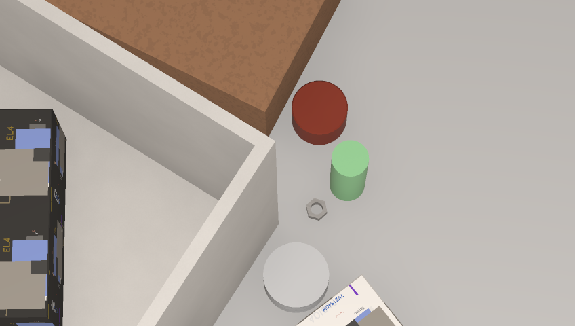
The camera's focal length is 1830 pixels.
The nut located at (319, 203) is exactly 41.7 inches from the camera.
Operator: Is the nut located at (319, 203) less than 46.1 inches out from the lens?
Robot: yes
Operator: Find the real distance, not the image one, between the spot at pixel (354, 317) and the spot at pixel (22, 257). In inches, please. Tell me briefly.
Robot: It comes to 7.4 inches.
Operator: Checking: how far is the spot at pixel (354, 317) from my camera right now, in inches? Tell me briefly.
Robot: It's 40.3 inches away.
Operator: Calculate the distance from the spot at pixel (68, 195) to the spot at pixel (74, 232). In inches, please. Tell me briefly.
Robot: It comes to 0.9 inches.
